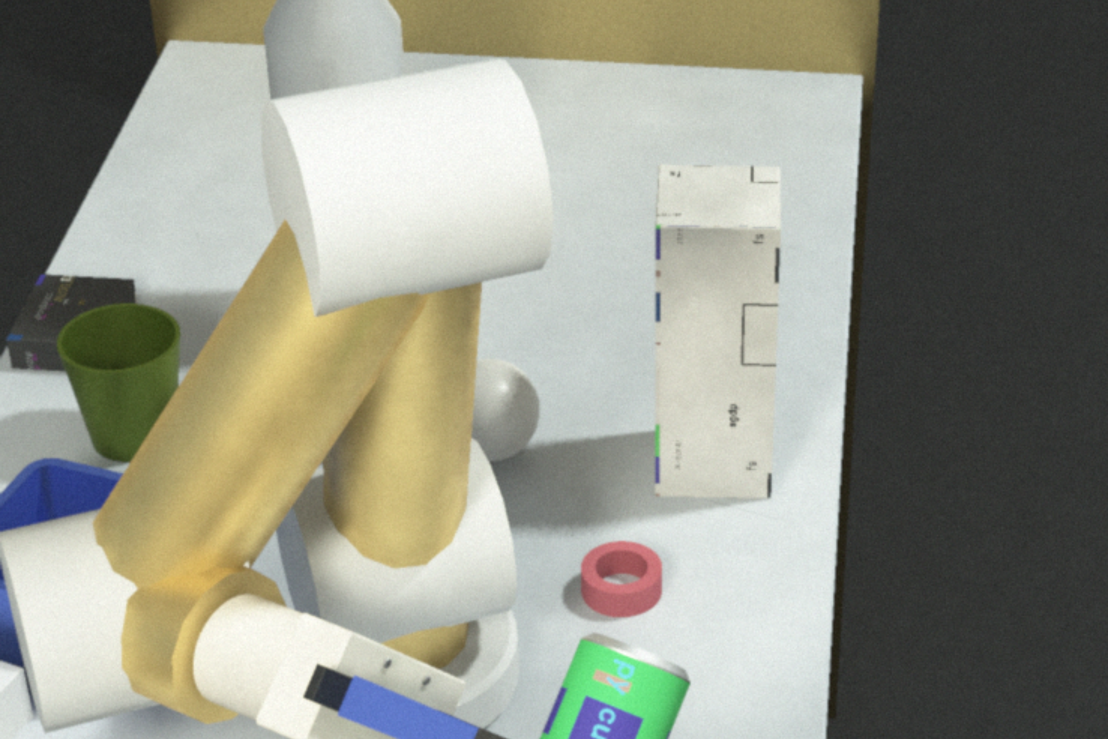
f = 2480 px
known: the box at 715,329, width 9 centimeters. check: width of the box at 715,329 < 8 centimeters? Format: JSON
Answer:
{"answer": false}
